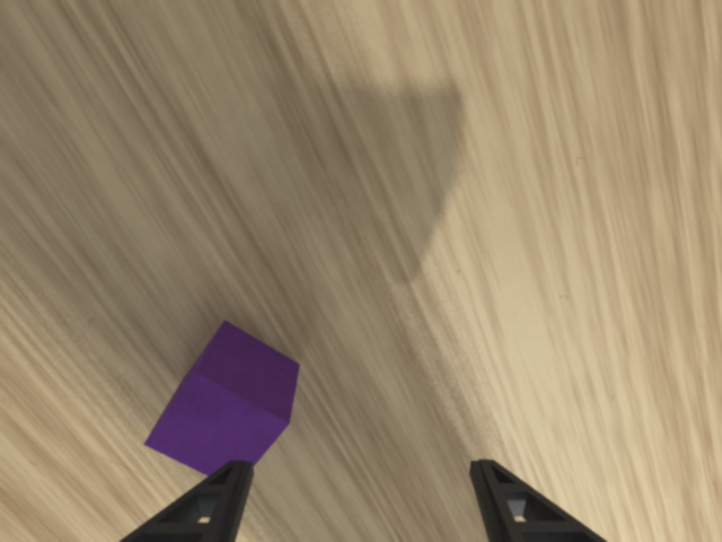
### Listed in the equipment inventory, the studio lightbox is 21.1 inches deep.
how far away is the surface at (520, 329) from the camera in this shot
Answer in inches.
6.2 inches

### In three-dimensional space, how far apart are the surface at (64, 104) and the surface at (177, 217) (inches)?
1.7 inches

